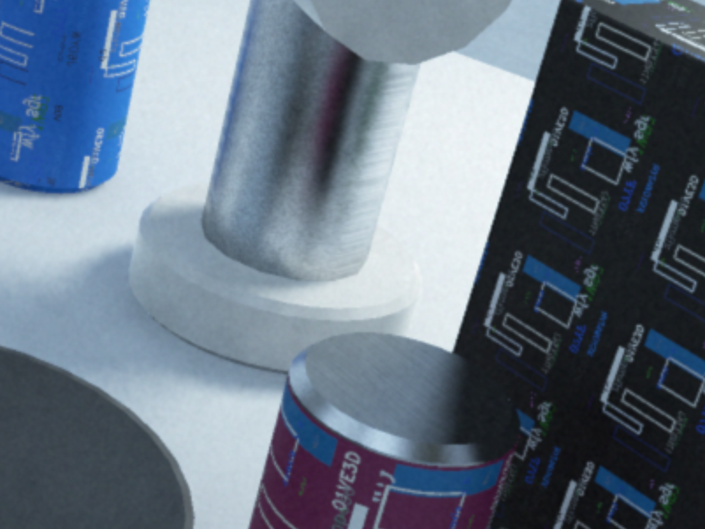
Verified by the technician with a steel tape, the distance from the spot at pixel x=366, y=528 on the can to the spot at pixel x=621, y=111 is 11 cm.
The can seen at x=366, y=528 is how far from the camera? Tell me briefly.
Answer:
The depth is 35.1 cm.
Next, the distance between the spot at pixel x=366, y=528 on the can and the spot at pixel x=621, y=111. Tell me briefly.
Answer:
I get 11 cm.
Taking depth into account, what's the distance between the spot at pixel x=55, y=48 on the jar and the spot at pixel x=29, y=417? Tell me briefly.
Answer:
18.8 cm
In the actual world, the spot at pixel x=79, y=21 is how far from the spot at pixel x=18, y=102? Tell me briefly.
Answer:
I get 3.8 cm.
